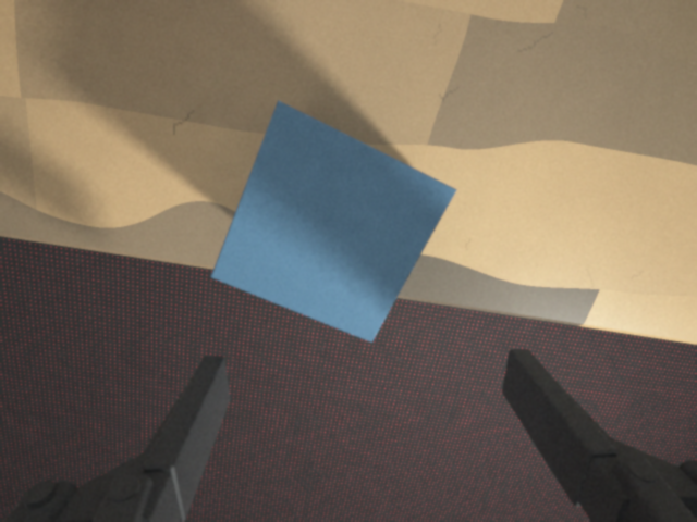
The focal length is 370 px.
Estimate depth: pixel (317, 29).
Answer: 4.5 in
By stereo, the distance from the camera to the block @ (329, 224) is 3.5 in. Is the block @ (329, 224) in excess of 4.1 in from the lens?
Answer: no
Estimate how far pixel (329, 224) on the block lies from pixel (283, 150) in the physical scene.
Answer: 0.8 in
